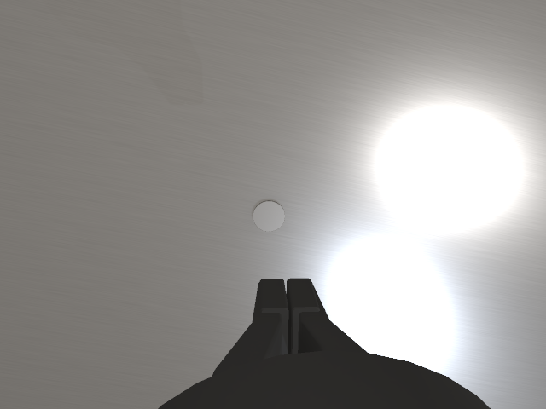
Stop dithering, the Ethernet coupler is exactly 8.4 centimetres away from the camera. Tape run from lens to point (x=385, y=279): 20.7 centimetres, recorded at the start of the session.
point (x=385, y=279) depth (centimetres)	20.7
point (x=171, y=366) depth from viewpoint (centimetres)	21.9
